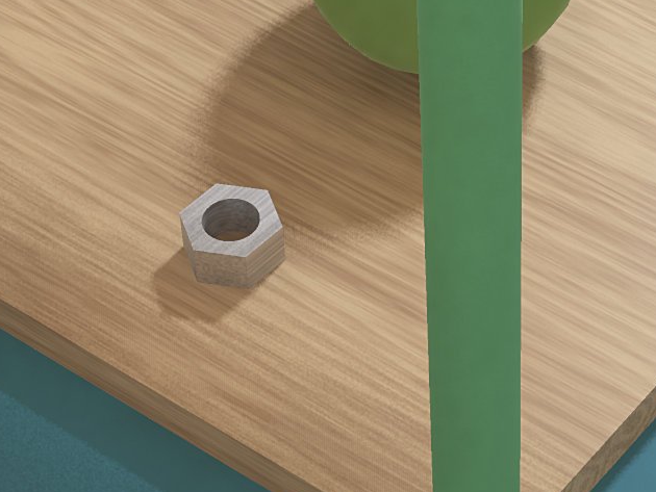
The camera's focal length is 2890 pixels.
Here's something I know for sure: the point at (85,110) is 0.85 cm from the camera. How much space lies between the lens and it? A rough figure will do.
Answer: That 0.85 cm doesn't fit this picture. I'd estimate 0.85 metres.
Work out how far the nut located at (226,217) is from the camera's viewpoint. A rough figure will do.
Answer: 0.81 metres.
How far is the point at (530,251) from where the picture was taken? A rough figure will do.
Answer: 0.81 metres.
